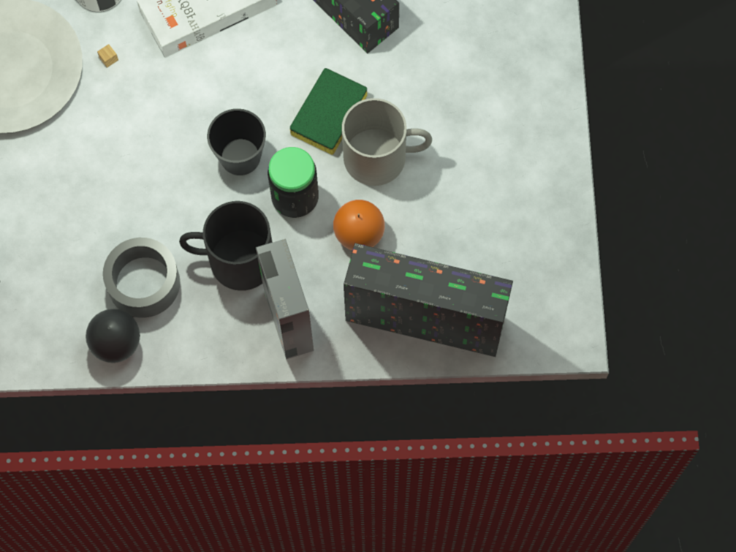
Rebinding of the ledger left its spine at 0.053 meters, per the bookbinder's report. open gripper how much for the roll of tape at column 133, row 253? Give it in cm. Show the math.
Distance from the camera ~ 240.8 cm
Edge pixels: (107, 289), (176, 265)
Size in the image = sqrt((176 - 107)**2 + (289 - 265)**2) = 73 px
Focal length ~ 1760 px
True size = distance from the camera * size in the image / focal length = 240.8 * 73 / 1760 = 10.0 cm
